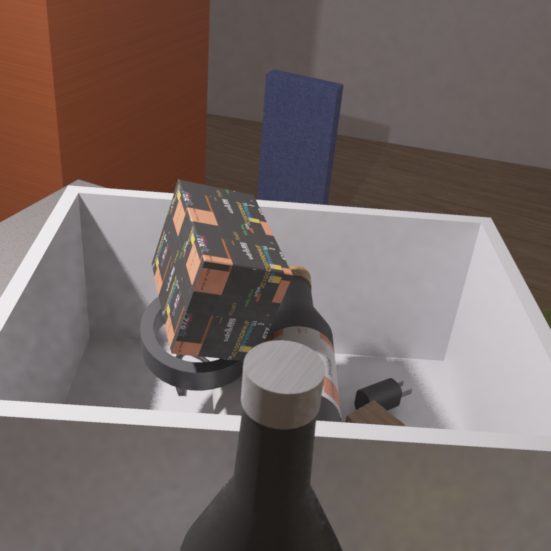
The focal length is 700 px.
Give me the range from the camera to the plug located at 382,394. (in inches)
25.7
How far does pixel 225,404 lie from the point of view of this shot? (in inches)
22.4
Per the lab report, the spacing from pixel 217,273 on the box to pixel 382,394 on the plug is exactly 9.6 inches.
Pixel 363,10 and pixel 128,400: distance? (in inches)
127.2
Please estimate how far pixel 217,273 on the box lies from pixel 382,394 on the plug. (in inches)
9.6
